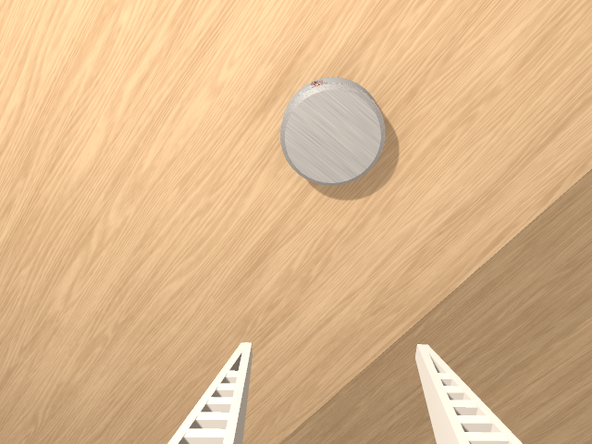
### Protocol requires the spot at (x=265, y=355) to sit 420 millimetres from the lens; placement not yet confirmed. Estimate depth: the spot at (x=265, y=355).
I'd estimate 529 millimetres.

